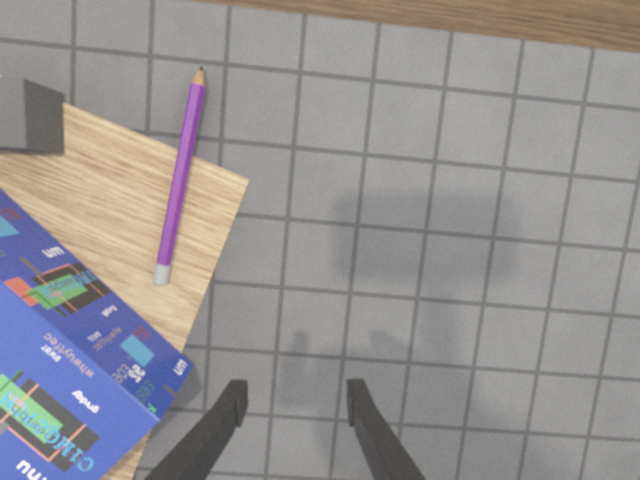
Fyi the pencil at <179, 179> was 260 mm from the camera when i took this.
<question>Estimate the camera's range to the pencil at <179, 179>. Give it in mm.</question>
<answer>260 mm</answer>
